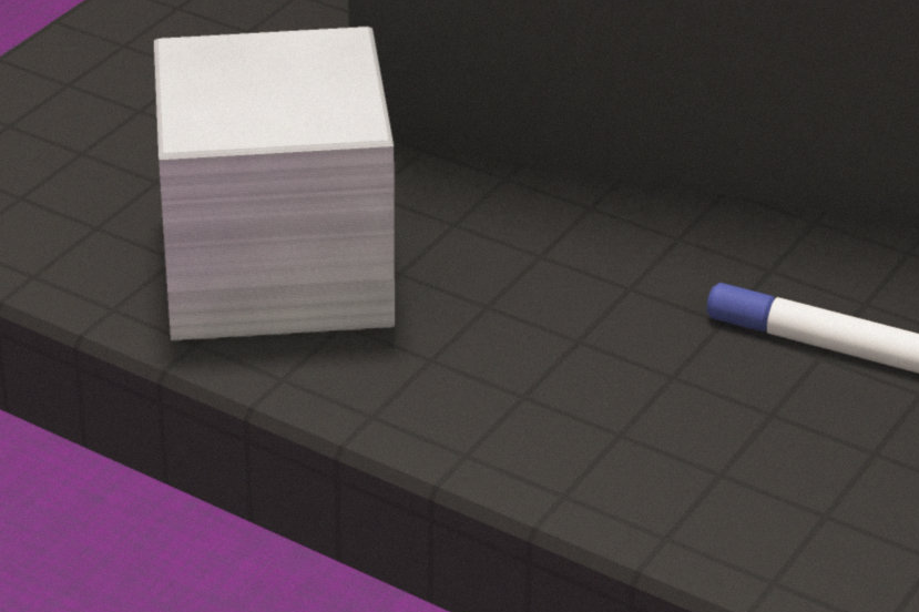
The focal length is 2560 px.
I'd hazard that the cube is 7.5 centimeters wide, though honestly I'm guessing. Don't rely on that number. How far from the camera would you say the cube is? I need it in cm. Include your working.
True span ≈ 4.5 cm
Opposite edges: (161, 190), (393, 176)
Apparent span = √((393 - 161)² + (190 - 176)²) = 232 px
Depth = focal length · true span / apparent span = 2560 · 4.5 / 232 = 49.7 cm
